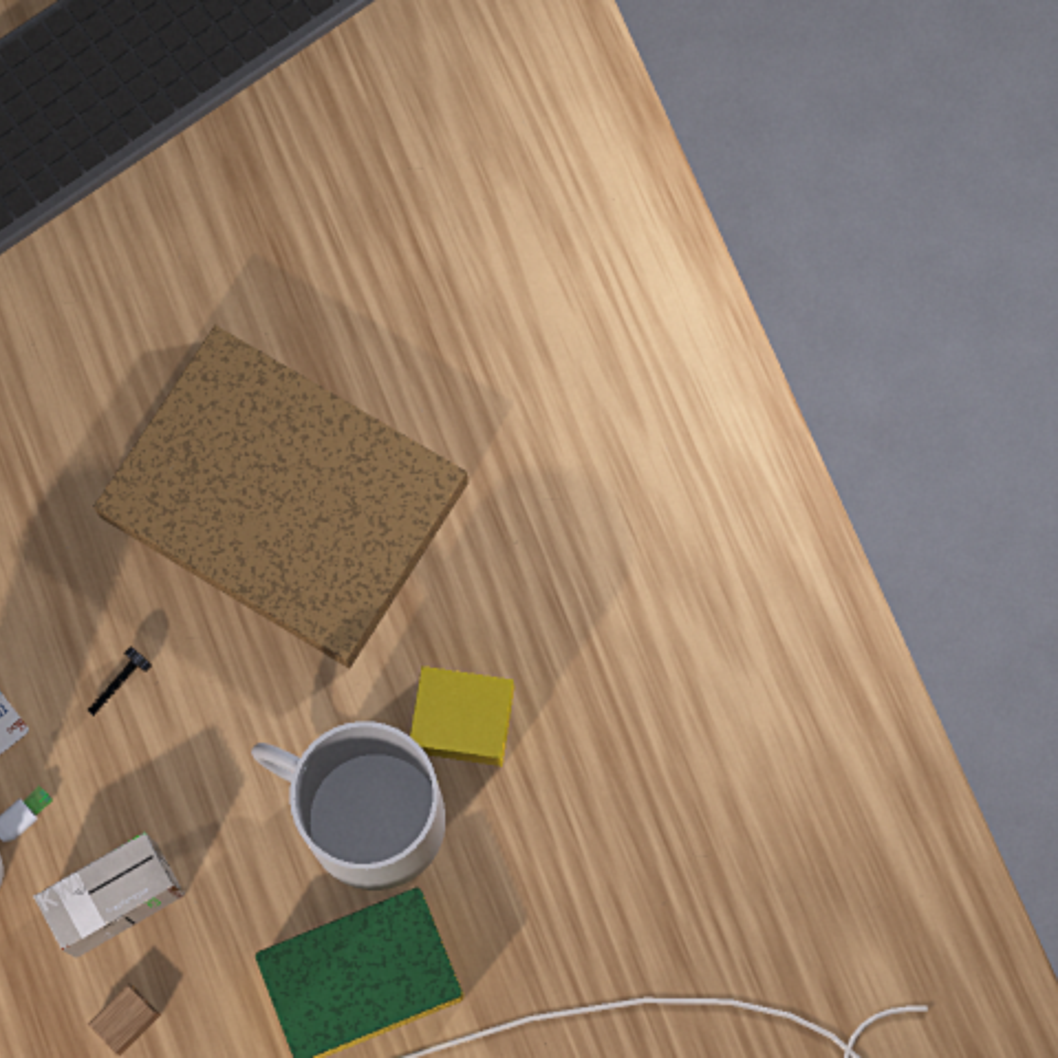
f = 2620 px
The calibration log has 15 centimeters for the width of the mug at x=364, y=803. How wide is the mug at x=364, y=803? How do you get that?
Physical span = 15.0 cm (from the question)
There's nothing to calculate: the width is 15.0 cm.
